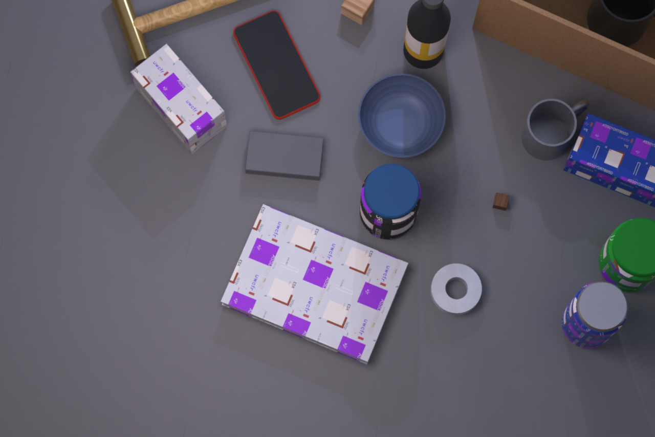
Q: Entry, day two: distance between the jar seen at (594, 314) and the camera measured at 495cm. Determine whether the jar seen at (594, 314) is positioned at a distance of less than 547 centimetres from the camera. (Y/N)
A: Y
